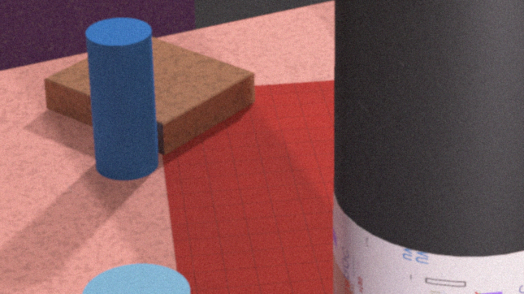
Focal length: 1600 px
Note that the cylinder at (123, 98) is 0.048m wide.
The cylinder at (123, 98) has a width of 0.048m.
